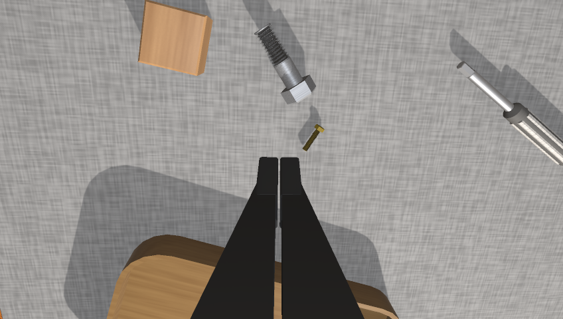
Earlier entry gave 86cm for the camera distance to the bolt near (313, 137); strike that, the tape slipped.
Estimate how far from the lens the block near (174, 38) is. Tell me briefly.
It's 17.4cm away.
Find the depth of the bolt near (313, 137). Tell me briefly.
Depth: 22.6cm.
